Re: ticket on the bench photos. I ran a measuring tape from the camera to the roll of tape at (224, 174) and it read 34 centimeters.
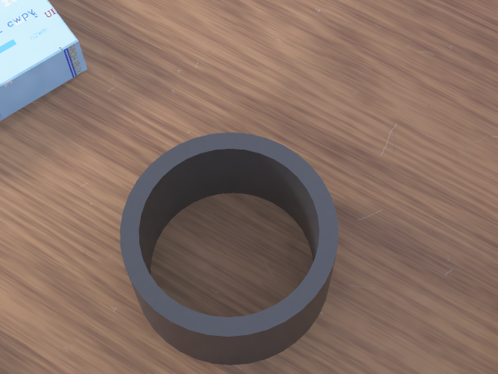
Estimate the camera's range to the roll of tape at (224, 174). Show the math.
Distance from the camera ≈ 34.0 cm, as given
No estimate is needed, so the answer is 34.0 cm.
